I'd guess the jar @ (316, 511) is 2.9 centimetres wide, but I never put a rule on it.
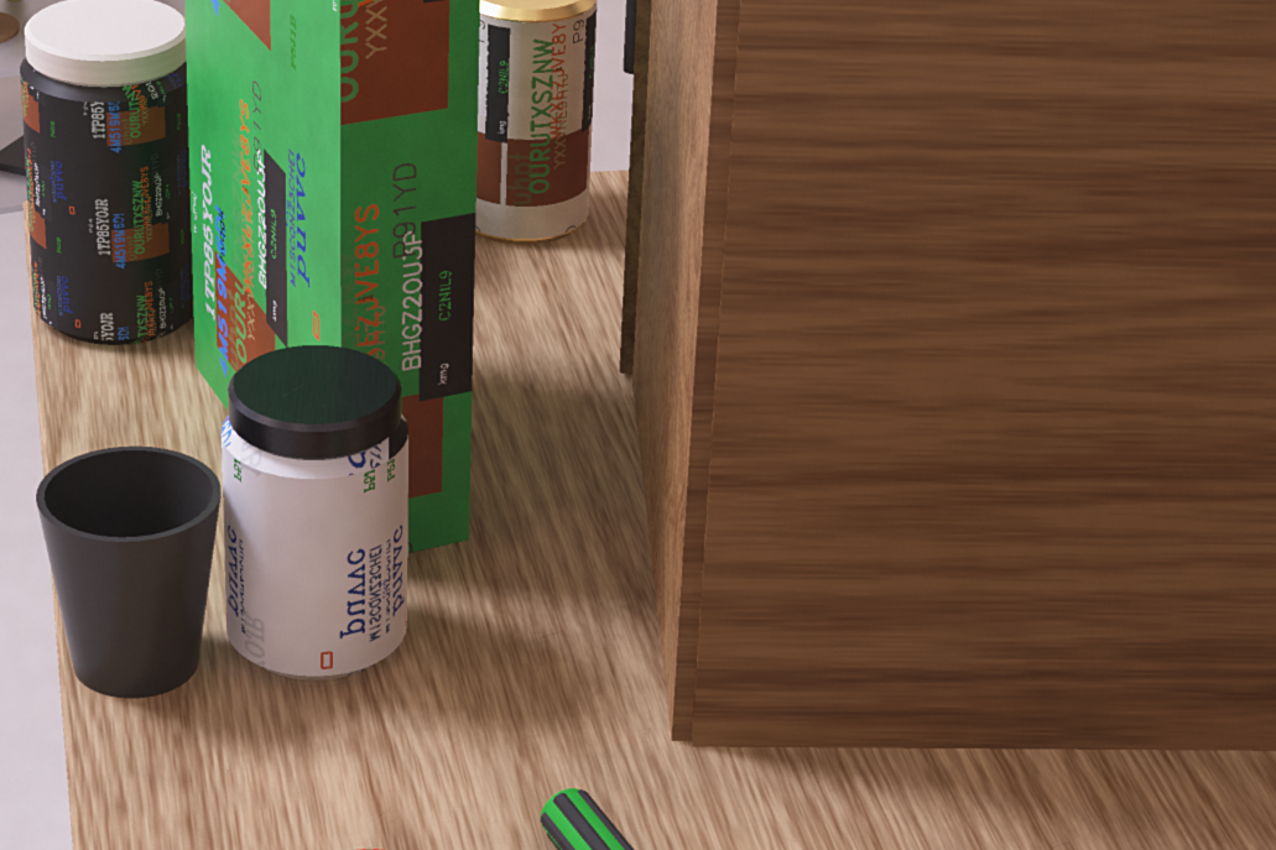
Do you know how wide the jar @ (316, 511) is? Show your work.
Distance from the camera: about 112.7 cm
Endpoints: (224, 512), (407, 512)
Size in the image = 407 - 224 = 183 px
Focal length: about 3050 px
Real size = distance from the camera * size in the image / focal length = 112.7 * 183 / 3050 = 6.8 cm
